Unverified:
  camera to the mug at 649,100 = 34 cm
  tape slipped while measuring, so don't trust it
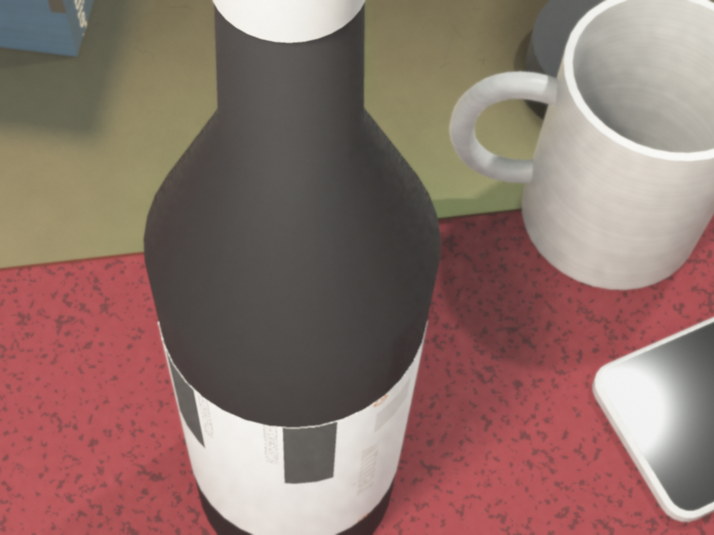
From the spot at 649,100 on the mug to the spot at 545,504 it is 17 cm.
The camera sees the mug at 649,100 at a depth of 52 cm.
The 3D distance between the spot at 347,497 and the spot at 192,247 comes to 14 cm.
